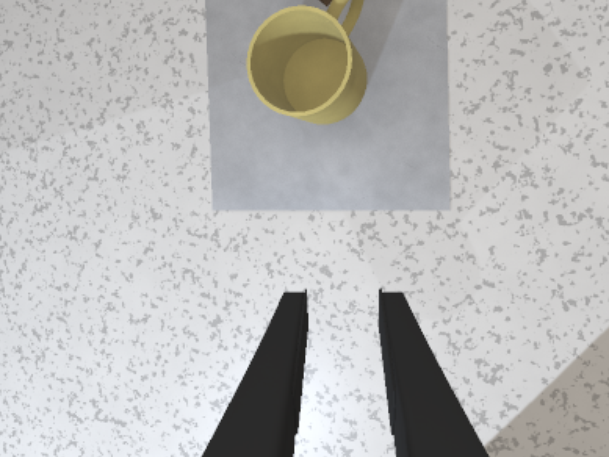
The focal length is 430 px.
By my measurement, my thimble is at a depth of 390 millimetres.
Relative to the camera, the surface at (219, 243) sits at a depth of 422 millimetres.
